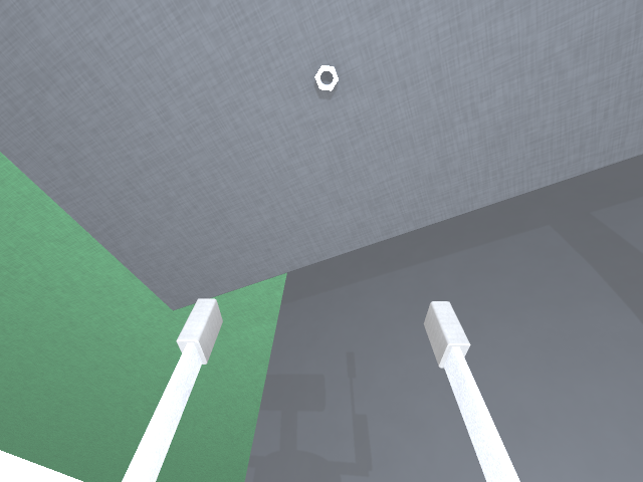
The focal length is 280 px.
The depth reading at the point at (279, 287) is 1.437 metres.
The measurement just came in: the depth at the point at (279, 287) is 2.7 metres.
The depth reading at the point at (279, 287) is 2.7 metres.
